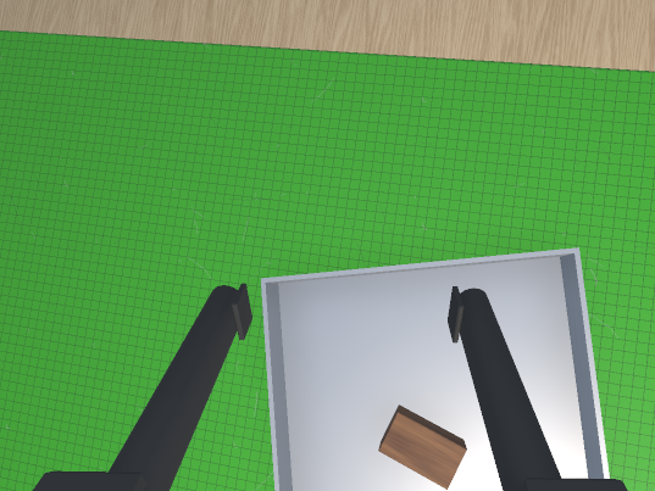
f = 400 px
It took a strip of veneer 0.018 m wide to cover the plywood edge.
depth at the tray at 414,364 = 0.344 m.
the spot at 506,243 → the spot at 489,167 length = 0.071 m.
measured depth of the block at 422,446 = 0.313 m.
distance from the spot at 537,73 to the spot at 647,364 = 0.274 m.
